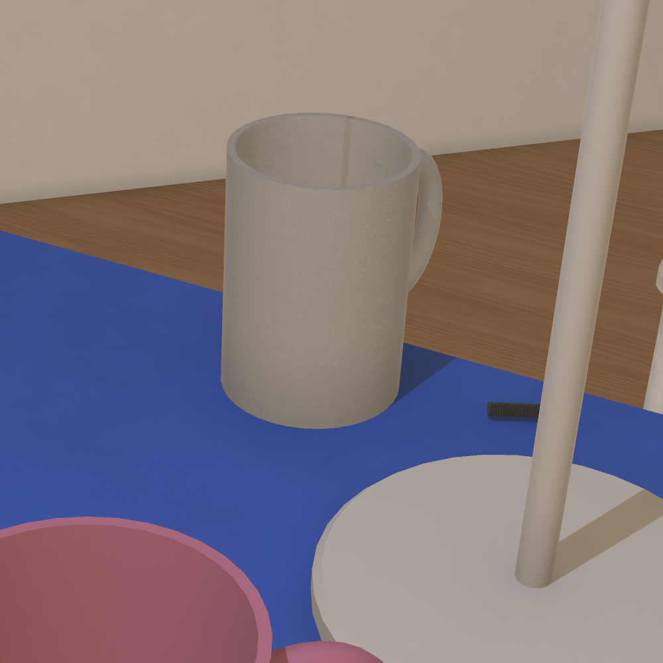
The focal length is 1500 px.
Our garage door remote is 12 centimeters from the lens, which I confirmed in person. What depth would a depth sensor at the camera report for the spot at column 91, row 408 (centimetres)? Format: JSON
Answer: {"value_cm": 57.8}
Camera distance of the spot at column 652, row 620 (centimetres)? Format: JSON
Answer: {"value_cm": 46.8}
